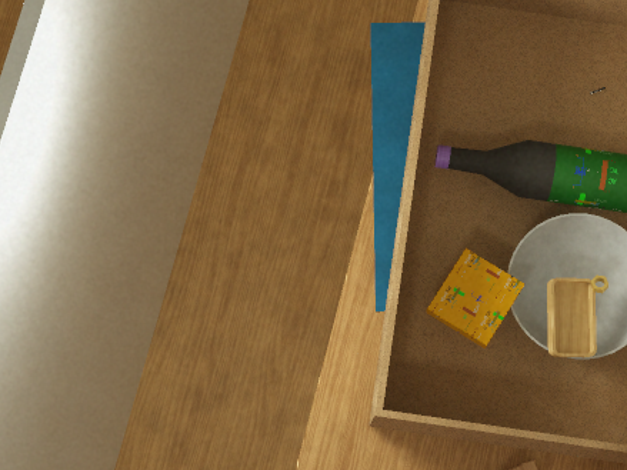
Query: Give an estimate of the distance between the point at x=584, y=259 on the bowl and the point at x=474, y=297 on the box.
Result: 0.2 m
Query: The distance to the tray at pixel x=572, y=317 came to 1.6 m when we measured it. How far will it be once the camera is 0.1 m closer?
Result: 1.5 m
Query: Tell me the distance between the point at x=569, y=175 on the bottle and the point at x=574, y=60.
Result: 0.2 m
